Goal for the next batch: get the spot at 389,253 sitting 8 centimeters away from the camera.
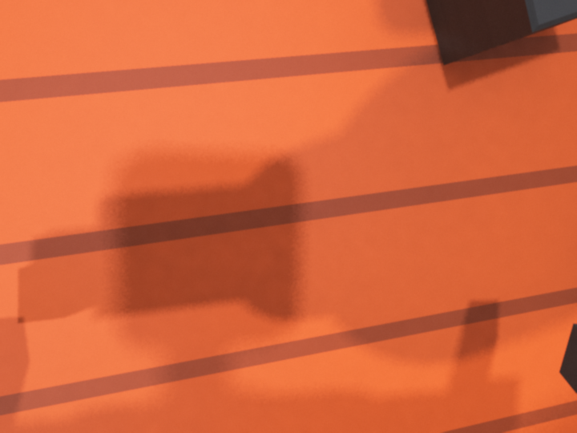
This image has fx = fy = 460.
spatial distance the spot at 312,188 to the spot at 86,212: 4.7 centimeters
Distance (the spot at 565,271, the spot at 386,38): 7.3 centimeters
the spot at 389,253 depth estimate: 10.5 centimeters
